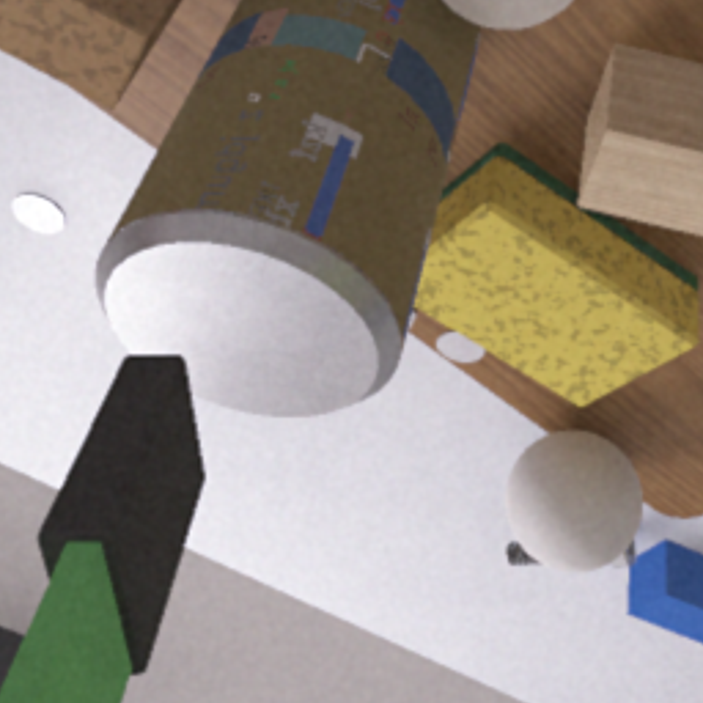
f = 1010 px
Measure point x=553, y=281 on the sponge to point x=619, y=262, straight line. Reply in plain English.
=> Somewhere around 0.02 m.
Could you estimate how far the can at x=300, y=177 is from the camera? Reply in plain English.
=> Approximately 0.2 m.
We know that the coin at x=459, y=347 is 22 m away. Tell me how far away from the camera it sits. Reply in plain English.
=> It looks closer to 0.4 m, so I'd double-check that 22 m.
